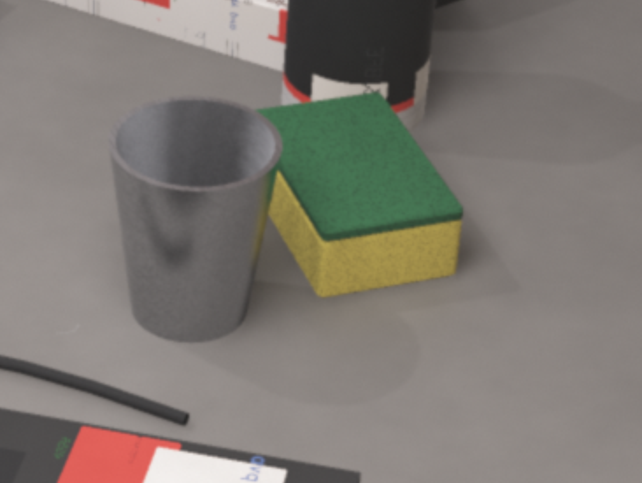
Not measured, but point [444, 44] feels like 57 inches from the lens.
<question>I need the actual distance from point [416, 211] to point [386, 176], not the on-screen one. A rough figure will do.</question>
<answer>1 inch</answer>
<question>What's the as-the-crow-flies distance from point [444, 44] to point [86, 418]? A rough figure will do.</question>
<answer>14 inches</answer>
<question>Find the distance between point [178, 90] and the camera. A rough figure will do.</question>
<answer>46 inches</answer>
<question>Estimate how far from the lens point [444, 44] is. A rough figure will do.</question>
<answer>48 inches</answer>
